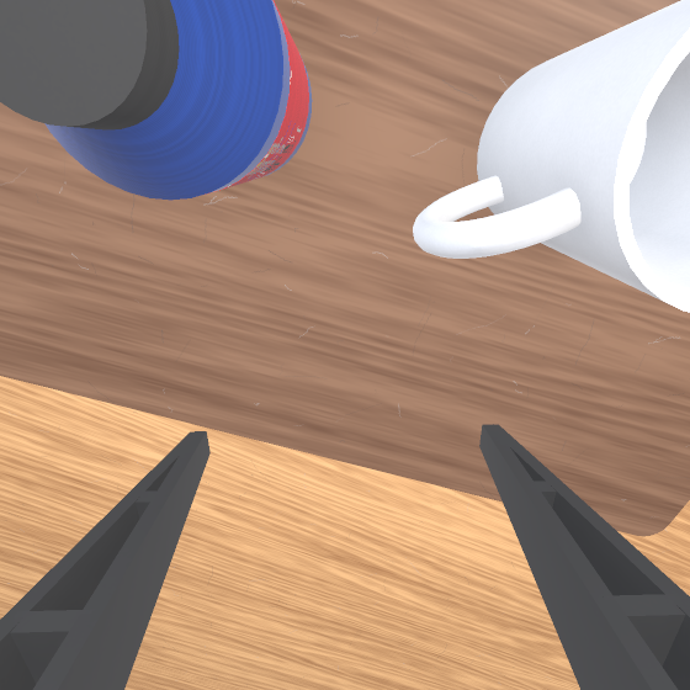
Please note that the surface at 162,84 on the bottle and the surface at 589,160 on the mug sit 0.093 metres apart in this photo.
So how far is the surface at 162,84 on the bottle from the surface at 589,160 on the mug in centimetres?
9.3 cm

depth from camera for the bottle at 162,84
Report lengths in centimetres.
7.6 cm

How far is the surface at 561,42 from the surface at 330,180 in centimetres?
10.6 cm

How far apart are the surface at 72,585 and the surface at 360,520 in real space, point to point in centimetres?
21.7 cm

